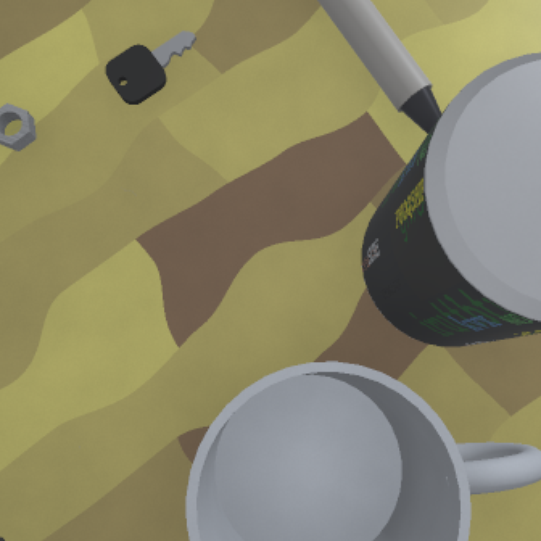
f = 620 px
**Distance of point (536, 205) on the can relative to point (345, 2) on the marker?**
Somewhere around 15.2 cm.

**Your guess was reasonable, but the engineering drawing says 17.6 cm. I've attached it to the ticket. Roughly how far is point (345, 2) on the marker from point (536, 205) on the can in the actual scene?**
Based on your figure, 17.6 cm.

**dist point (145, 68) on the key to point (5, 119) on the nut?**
Straight line: 7.4 cm.

